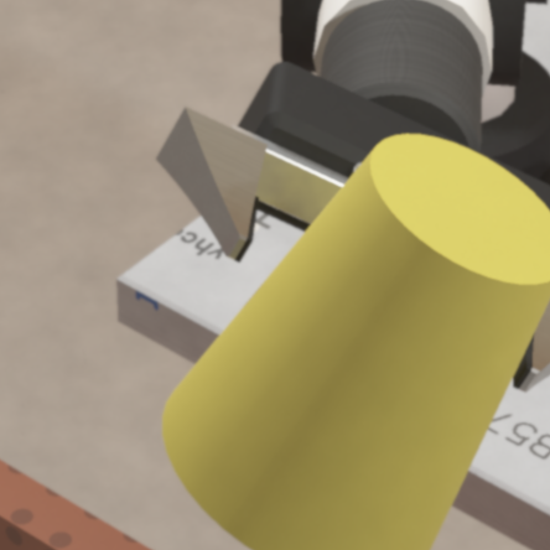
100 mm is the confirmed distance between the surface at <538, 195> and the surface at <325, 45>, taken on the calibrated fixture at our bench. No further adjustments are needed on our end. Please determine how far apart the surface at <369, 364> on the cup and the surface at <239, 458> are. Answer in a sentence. The distance from the surface at <369, 364> on the cup to the surface at <239, 458> is 49 mm.
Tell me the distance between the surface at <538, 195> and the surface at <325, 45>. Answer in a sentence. Measured point to point, the surface at <538, 195> and the surface at <325, 45> are 100 mm apart.
